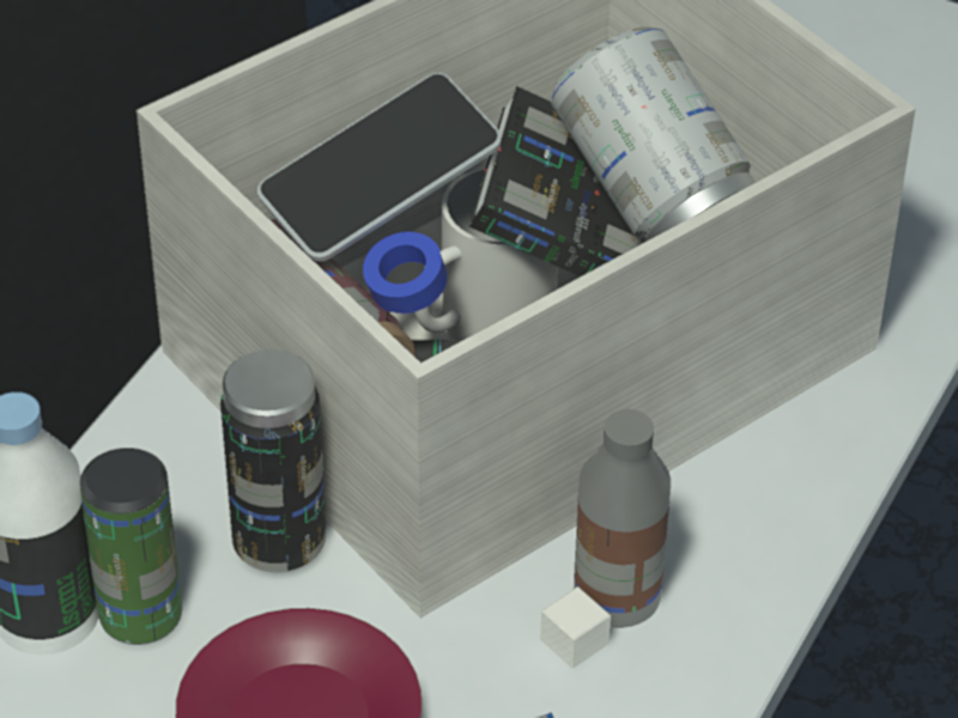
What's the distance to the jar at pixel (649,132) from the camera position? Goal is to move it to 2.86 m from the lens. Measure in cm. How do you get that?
Physical size ≈ 8.9 cm
Edge pixels: (591, 168), (706, 95)
Size in the image = sqrt((706 - 591)^2 + (168 - 95)^2) = 136 px
Focal length ≈ 2680 px
Distance from the camera = focal length * physical size / size in the image = 2680 * 8.9 / 136 = 175.4 cm
